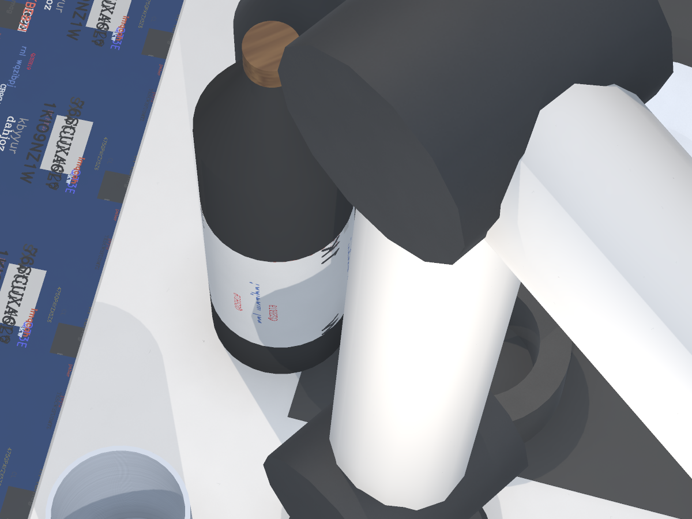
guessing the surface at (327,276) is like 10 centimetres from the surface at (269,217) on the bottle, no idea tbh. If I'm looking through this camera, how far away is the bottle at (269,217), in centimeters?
119.4 centimetres.

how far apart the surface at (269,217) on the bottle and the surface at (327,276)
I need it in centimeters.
9.8 centimetres.

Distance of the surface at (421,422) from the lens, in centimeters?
101 centimetres.

